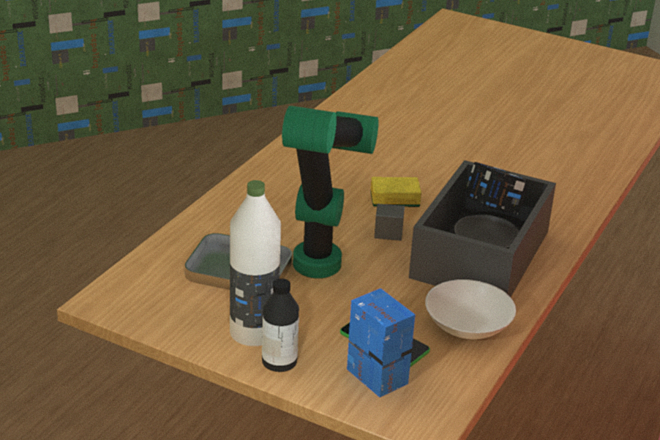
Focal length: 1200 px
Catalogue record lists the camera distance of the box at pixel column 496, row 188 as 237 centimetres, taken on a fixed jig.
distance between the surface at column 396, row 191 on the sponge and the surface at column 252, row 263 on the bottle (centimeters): 60
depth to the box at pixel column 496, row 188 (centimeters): 237
